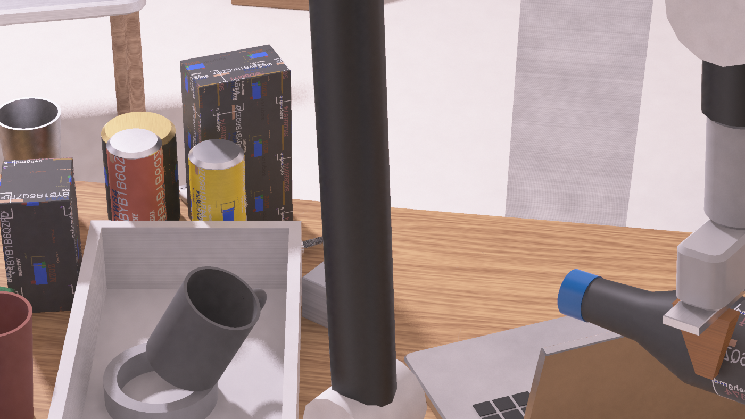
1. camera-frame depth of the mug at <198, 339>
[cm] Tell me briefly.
The mug at <198, 339> sits about 139.3 centimeters away.
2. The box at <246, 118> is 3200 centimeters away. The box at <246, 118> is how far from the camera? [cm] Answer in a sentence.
Roughly 161.6 centimeters. The 3200 centimeters figure must have the wrong number or unit.
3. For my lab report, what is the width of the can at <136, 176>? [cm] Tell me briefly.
Looks like 5.2 centimeters.
